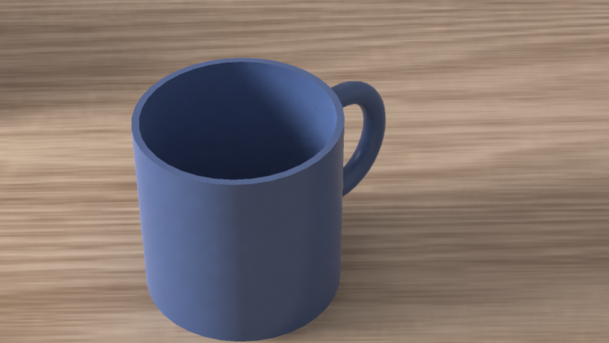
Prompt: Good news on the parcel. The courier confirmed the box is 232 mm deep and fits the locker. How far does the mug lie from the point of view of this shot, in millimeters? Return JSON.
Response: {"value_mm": 534}

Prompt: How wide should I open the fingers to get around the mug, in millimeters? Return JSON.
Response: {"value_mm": 86}

